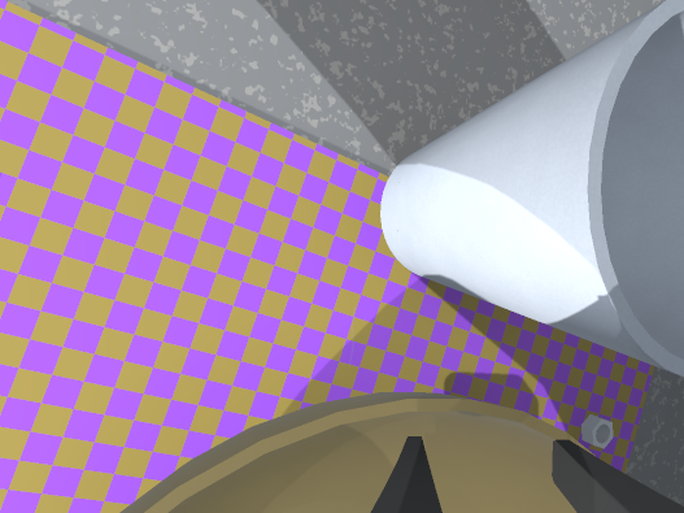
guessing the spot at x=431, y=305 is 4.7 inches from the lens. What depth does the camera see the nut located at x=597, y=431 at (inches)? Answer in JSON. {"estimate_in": 8.7}
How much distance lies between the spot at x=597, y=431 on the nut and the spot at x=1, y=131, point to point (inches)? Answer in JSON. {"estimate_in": 10.3}
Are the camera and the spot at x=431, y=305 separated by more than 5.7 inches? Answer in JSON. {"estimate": true}
